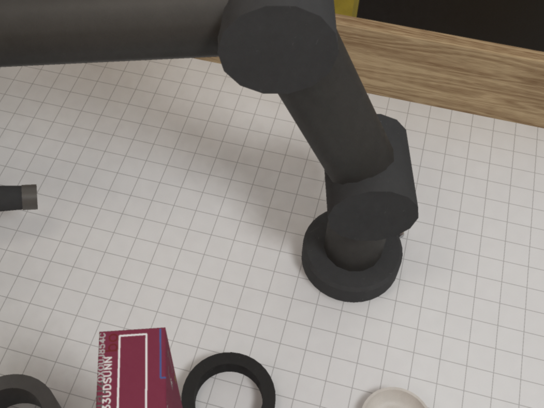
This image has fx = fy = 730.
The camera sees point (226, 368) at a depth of 84 centimeters.
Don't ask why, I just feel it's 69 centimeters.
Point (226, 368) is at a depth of 84 centimeters.
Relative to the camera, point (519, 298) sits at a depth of 91 centimeters.
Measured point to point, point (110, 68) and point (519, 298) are 67 centimeters apart.
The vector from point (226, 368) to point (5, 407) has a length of 25 centimeters.
